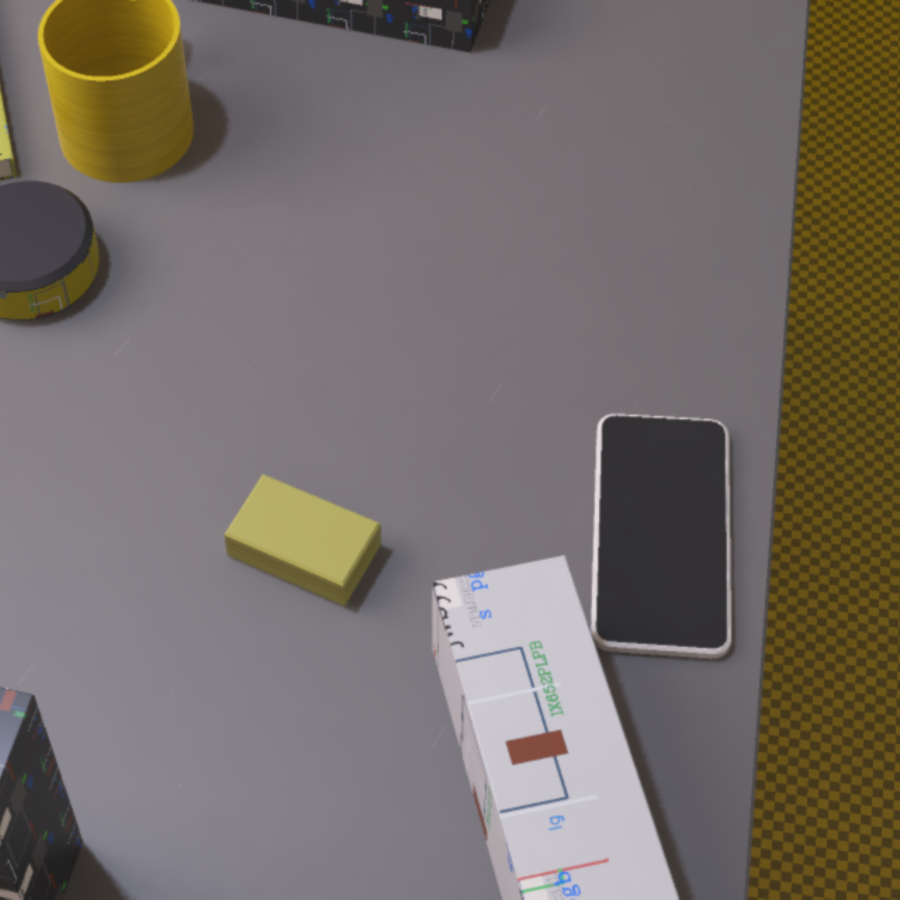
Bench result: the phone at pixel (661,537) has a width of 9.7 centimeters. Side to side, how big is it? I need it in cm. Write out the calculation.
Real span ≈ 9.7 cm (as stated)
Answer: 9.7 cm
